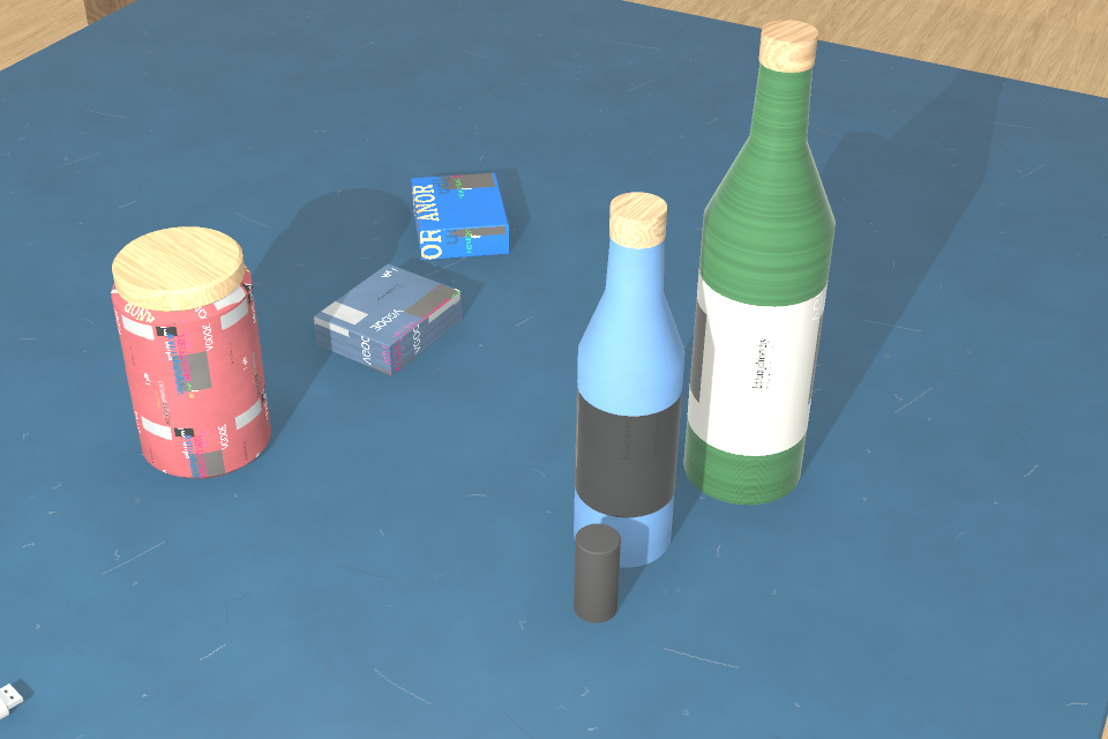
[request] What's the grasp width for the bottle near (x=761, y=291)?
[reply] 73 mm
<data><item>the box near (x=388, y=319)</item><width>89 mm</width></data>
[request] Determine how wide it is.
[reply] 89 mm
